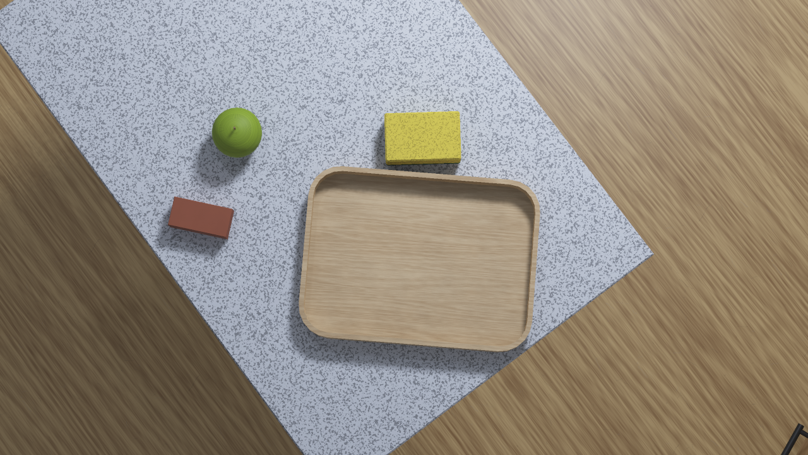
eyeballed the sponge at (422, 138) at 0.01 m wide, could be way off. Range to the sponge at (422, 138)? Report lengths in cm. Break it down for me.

Physical span ≈ 6.8 cm
Edge pixels: (422, 112), (423, 163)
Apparent span = sqrt((423 - 422)^2 + (163 - 112)^2) = 51 px
Focal length ≈ 1900 px
Depth = focal length * physical span / apparent span = 1900 * 6.8 / 51 = 253.3 cm
